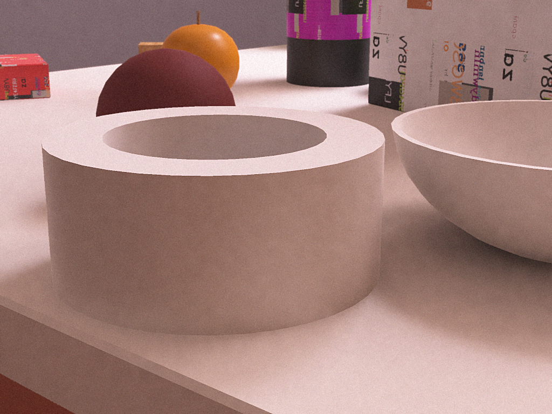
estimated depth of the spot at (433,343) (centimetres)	24.2
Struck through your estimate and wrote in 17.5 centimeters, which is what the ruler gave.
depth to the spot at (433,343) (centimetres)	17.5
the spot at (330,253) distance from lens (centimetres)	18.4
